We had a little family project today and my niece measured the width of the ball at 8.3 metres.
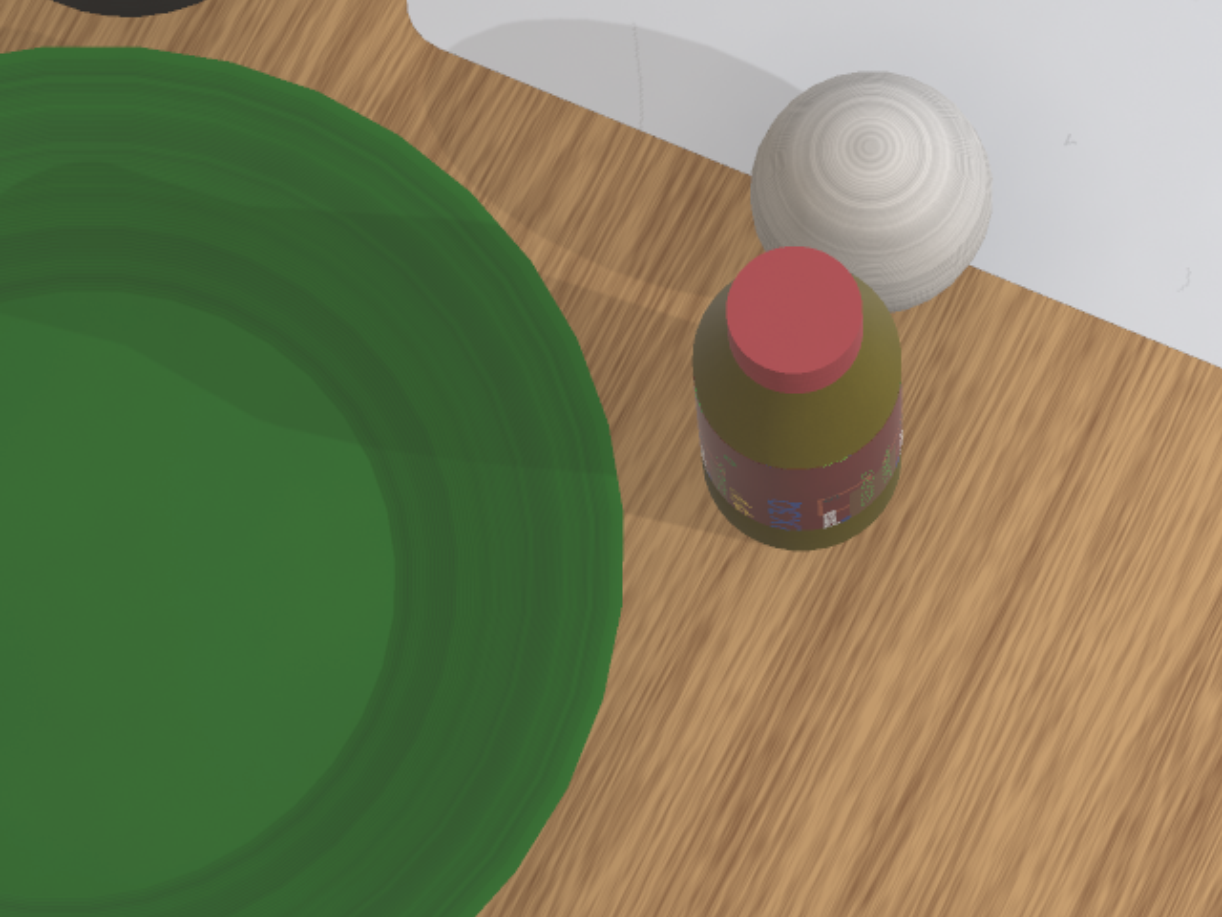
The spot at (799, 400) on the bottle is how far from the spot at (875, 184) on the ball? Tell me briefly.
About 0.07 metres.

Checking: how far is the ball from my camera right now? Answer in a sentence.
The camera is 1.39 metres from the ball.

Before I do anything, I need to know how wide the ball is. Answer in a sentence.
That 8.3 metres doesn't fit this picture. I'd estimate 0.06 metres.

